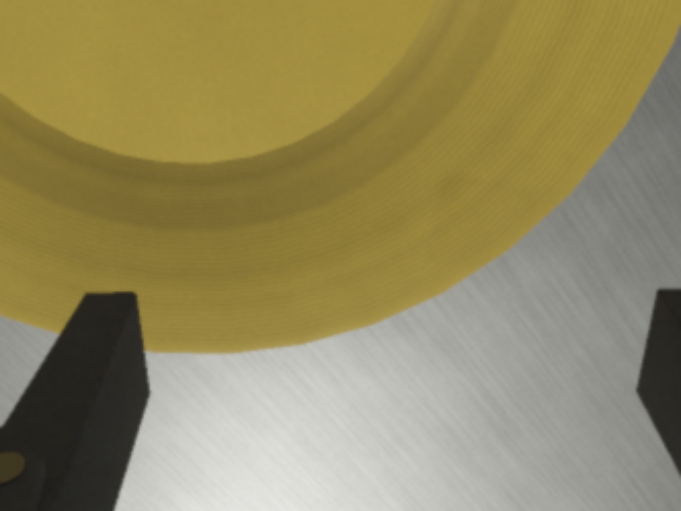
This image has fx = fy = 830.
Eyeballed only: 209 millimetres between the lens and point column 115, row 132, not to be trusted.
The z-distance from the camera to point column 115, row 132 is 180 millimetres.
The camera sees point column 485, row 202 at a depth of 176 millimetres.
